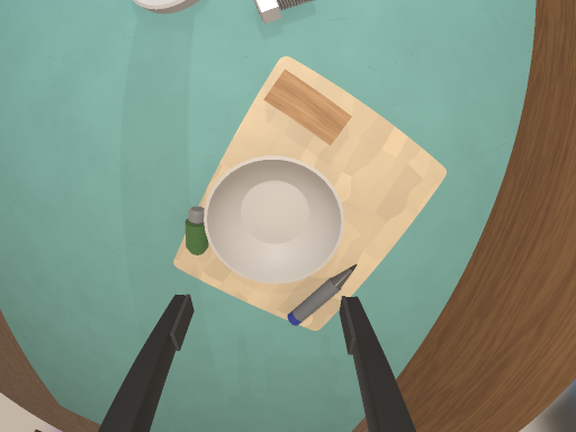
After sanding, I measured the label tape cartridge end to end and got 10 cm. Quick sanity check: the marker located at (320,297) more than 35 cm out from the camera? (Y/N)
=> N
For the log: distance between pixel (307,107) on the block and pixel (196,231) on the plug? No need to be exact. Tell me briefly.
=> My estimate is 15 cm.
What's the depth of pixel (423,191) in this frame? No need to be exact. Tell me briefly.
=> Around 27 cm.
